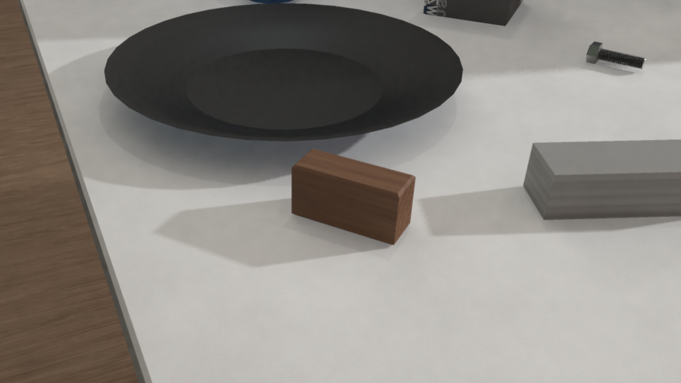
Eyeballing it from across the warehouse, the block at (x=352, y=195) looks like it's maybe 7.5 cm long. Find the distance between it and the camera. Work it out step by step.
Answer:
Physical size: about 5.4 cm
Edges: (291, 180), (411, 212)
Size in pixels = sqrt((411 - 291)^2 + (212 - 180)^2) = 124 px
Focal length: about 690 px
Distance from the camera = focal length * physical size / size in pixels = 690 * 5.4 / 124 = 30.0 cm
